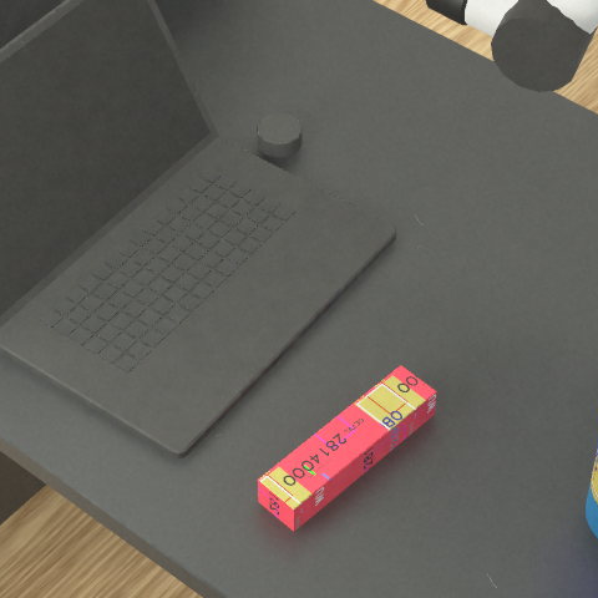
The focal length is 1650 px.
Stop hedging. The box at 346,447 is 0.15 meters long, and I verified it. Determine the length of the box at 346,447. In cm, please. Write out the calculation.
Physical span ≈ 15.0 cm (as stated)
So the length is 15.0 cm.
